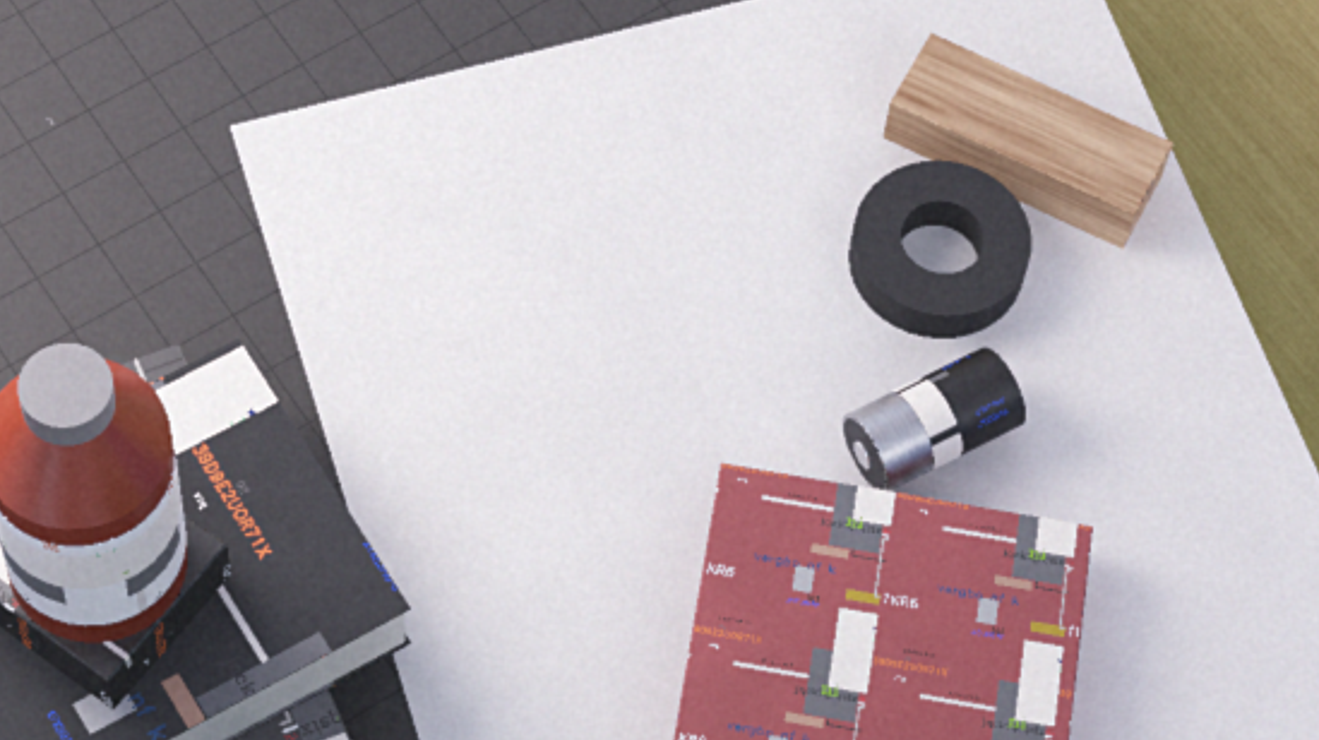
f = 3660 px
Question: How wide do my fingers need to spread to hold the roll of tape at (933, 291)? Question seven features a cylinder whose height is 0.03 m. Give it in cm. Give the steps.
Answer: Depth ≈ 140.3 cm
Edges: (855, 228), (1025, 271)
Size in pixels = √((1025 - 855)² + (271 - 228)²) = 175 px
True size = depth × size in pixels / focal length = 140.3 × 175 / 3660 = 6.7 cm
